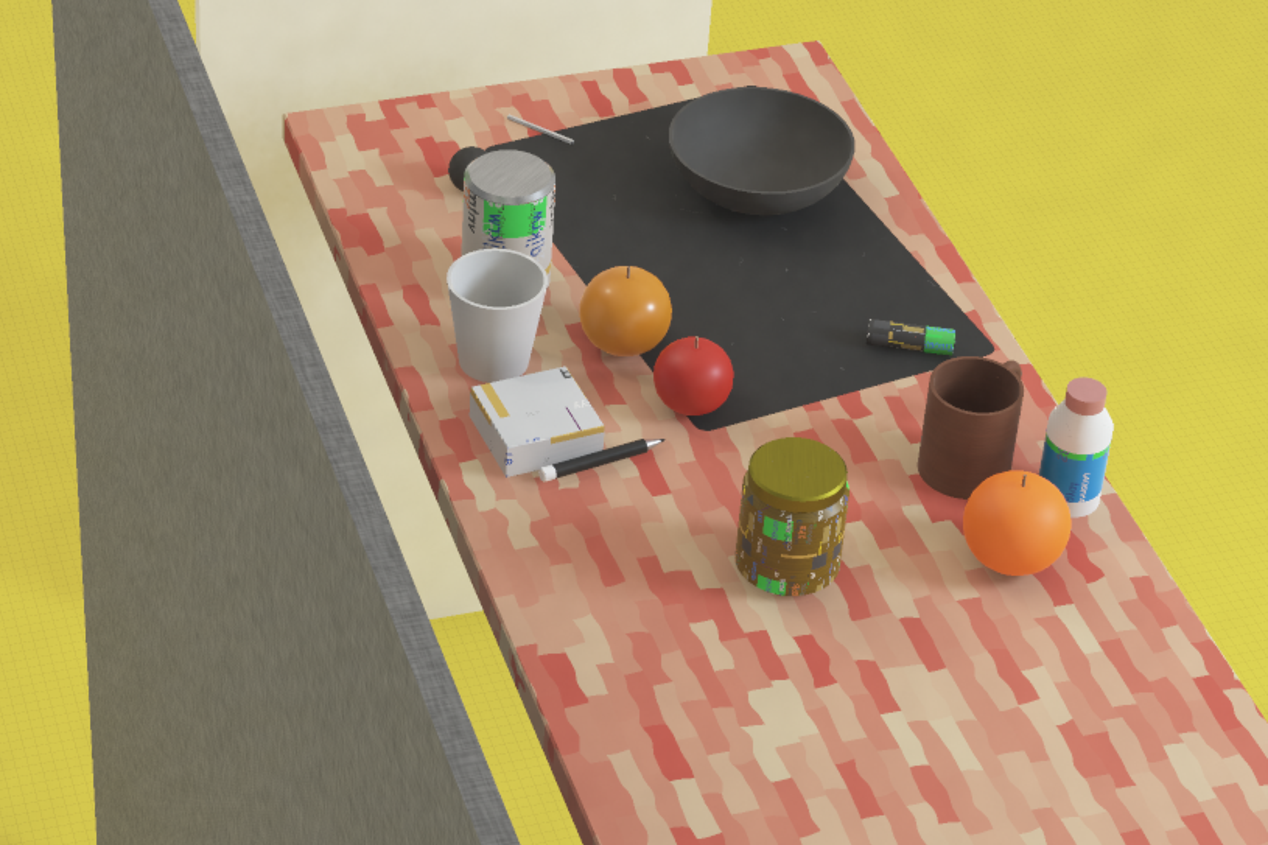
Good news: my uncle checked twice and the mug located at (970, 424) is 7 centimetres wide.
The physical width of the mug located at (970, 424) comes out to 7 centimetres.
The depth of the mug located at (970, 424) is 264 centimetres.
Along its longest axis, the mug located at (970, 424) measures 11 centimetres.
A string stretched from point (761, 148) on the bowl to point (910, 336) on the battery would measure 29 centimetres.
